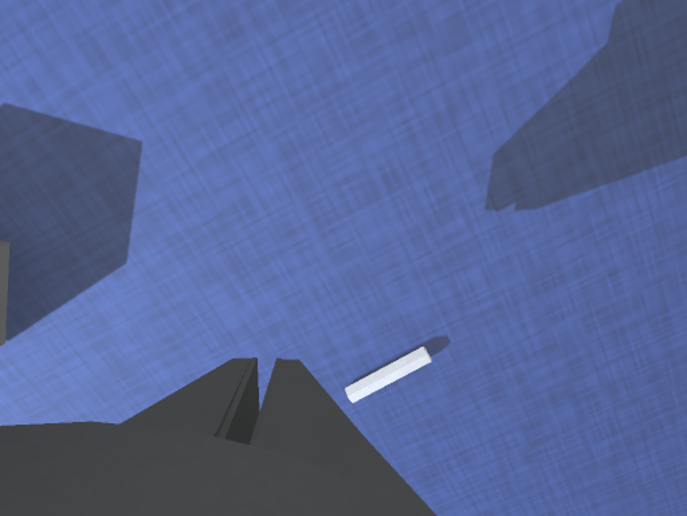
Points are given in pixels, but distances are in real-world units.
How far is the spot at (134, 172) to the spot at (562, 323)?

16.8 cm.

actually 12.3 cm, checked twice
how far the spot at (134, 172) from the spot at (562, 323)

12.3 cm.

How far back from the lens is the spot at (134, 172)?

9.4 cm.

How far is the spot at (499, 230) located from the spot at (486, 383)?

4.7 cm.

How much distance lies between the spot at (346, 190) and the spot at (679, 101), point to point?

8.5 cm.

